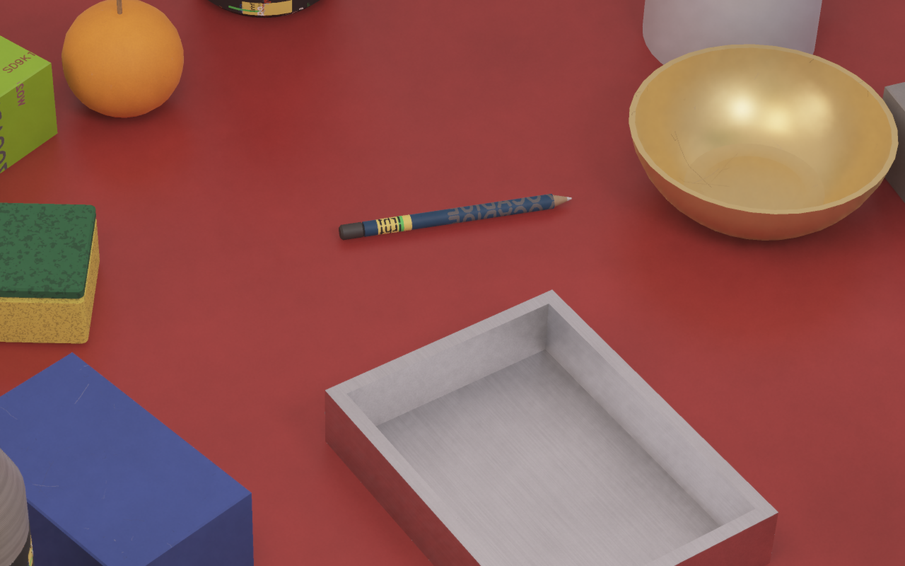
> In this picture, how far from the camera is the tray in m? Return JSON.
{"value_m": 1.15}
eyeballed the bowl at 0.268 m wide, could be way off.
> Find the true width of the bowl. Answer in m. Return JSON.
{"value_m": 0.126}
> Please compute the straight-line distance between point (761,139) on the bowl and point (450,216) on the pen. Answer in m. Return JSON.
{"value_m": 0.168}
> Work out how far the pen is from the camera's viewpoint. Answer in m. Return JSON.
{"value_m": 1.261}
